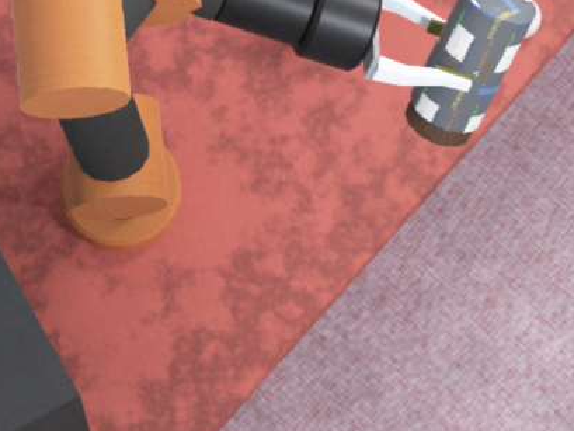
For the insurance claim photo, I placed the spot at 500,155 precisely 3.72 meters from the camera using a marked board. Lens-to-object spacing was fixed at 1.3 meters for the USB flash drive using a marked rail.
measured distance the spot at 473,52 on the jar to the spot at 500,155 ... 1.22 meters
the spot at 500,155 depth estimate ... 3.72 meters
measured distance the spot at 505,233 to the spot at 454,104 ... 1.17 meters
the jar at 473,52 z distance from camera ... 2.51 meters
